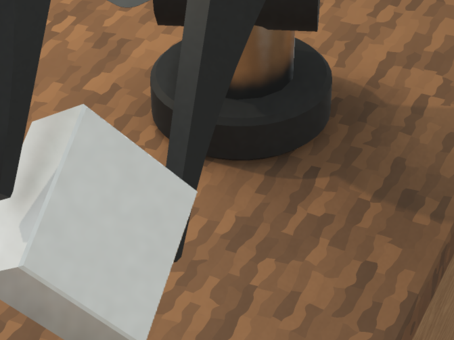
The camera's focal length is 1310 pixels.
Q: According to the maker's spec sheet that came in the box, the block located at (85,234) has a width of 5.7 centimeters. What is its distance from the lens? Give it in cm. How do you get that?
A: Actual span = 5.7 cm (your figure)
Edge pixels: (10, 197), (171, 265)
Apparent span = √((171 − 10)² + (265 − 197)²) = 175 px
Depth = focal length × actual span ÷ apparent span = 1310 × 5.7 ÷ 175 = 42.7 cm
